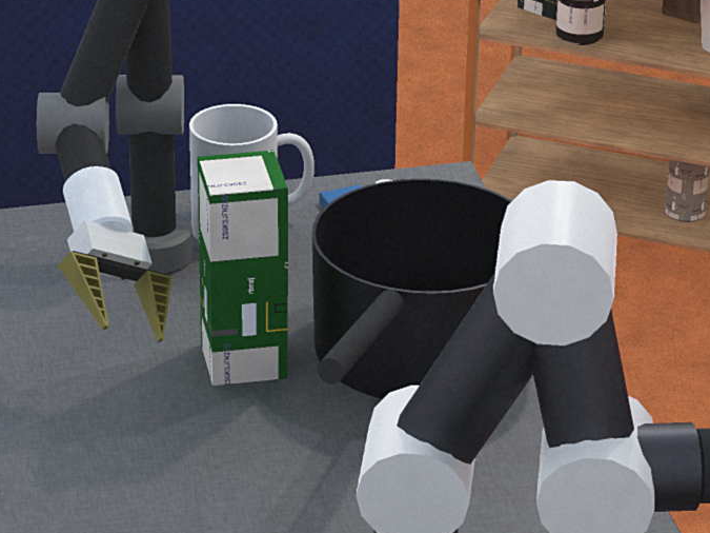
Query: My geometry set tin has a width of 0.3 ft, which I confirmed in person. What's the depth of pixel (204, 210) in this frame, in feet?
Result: Close to 7.2 ft.
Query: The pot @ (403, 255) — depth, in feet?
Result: 7.8 ft, roughly.
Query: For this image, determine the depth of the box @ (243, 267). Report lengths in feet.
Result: 7.2 ft.
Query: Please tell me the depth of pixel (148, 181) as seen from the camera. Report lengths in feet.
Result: About 7.8 ft from the camera.
